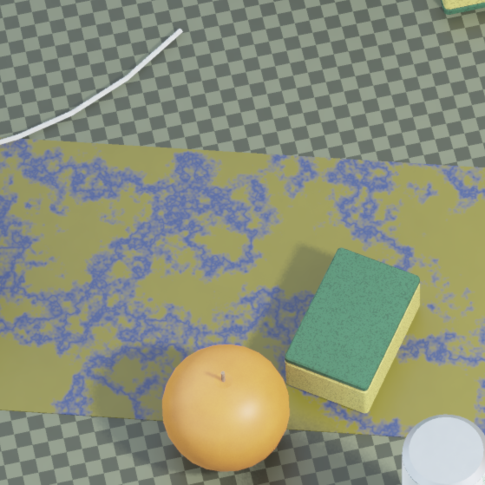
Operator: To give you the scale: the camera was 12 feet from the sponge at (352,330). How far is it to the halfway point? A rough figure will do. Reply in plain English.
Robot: That comes to 6 feet.
